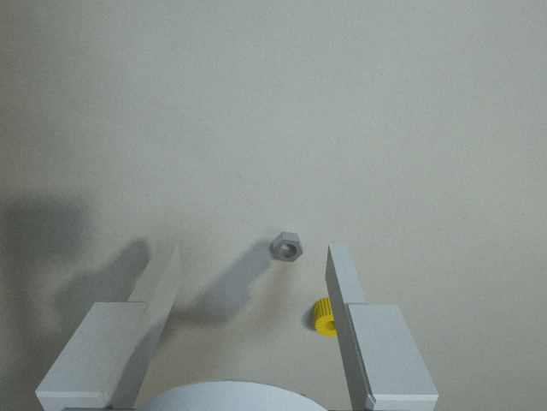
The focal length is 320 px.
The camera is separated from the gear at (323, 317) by 25.7 centimeters.
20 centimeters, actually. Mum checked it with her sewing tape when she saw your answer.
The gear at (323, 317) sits 20 centimeters from the camera.
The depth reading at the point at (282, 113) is 15.4 centimeters.
